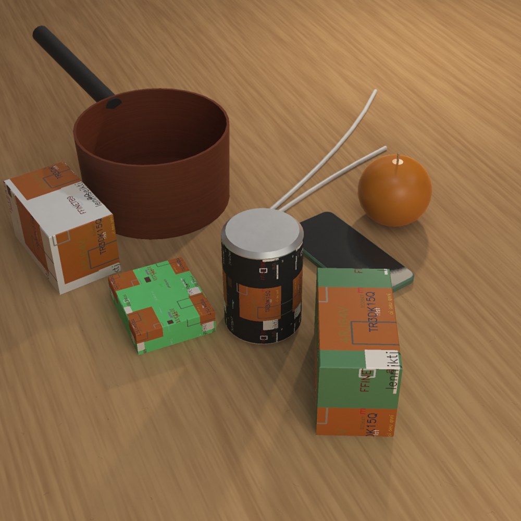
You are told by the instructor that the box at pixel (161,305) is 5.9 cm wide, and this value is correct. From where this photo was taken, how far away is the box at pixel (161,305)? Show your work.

Physical span: about 5.9 cm (from the question)
Edge pixels: (120, 316), (202, 291)
Span in pixels = sqrt((202 - 120)^2 + (316 - 291)^2) = 86 px
Focal length: about 870 px
Distance from the camera = focal length * physical span / span in pixels = 870 * 5.9 / 86 = 59.7 cm
